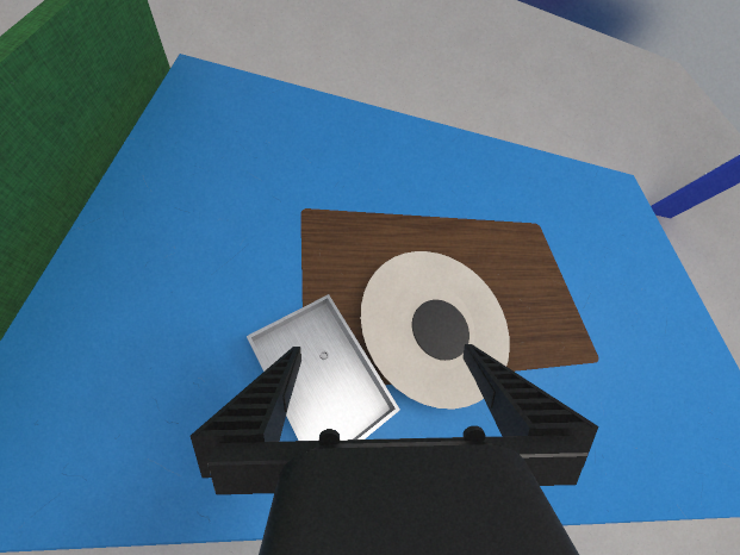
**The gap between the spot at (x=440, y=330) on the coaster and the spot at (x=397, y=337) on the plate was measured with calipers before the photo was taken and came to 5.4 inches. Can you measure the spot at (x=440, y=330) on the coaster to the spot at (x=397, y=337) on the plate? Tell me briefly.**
It's 5.4 inches.

